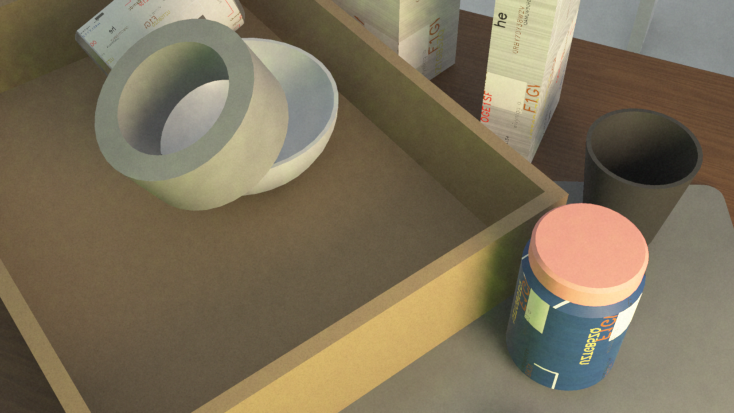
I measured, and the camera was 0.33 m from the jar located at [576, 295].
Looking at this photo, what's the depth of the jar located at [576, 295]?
0.33 m.
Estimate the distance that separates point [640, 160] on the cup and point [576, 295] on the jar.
~0.136 m.
